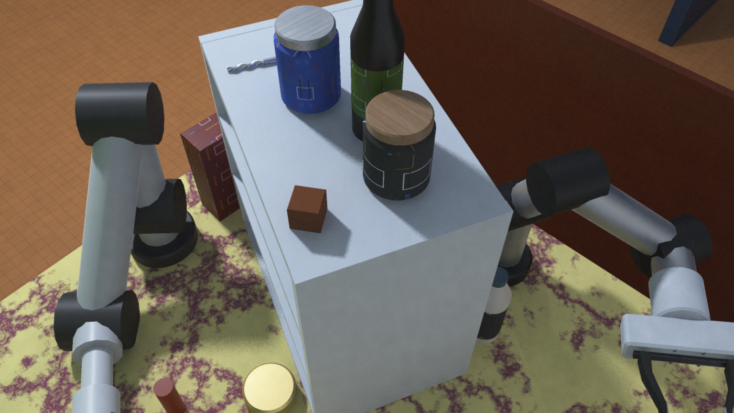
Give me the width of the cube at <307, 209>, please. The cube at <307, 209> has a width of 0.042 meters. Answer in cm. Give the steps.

True size ~ 4.2 cm, as given
There's nothing to calculate: the width is 4.2 cm.
